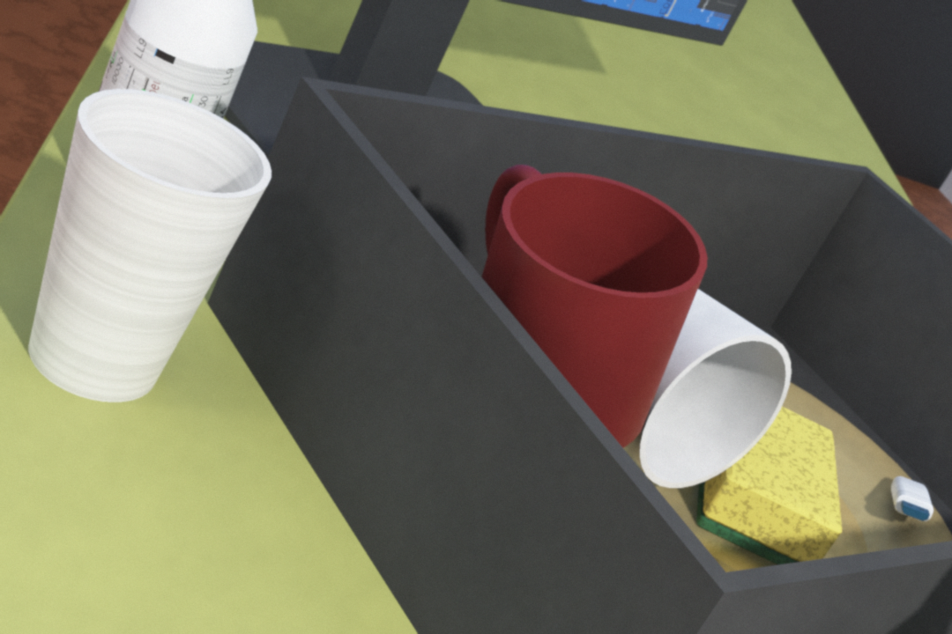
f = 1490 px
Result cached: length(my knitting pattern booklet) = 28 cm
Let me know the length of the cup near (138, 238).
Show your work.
Distance ≈ 58.8 cm
Edge pixels: (120, 400), (183, 101)
Size in pixels = √((183 − 120)² + (400 − 101)²) = 306 px
True size = distance × size in pixels ÷ focal length = 58.8 × 306 ÷ 1490 = 12.1 cm
